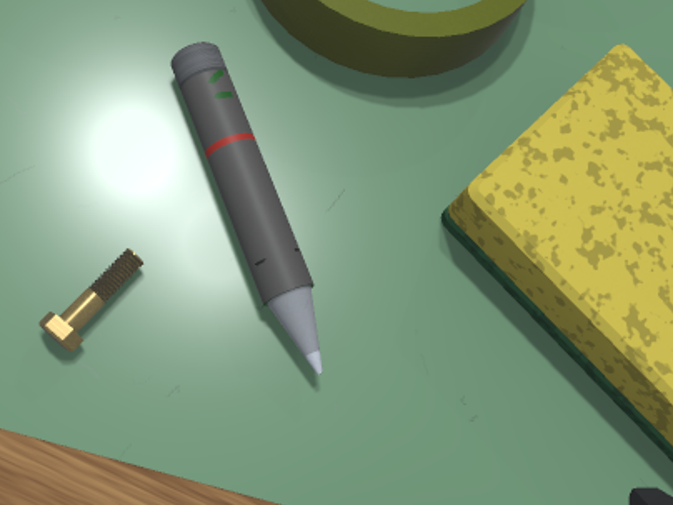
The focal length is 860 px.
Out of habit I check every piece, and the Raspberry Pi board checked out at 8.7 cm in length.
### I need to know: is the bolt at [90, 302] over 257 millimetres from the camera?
No.

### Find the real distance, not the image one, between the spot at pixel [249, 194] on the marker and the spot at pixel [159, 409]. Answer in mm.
Approximately 57 millimetres.

